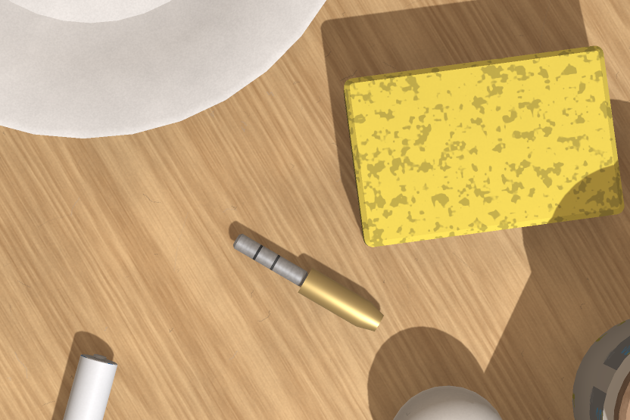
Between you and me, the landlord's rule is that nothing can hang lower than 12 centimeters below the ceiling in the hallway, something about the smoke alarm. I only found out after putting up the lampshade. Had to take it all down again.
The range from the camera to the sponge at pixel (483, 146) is 69 centimeters.
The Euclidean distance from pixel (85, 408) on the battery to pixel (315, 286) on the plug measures 10 centimeters.
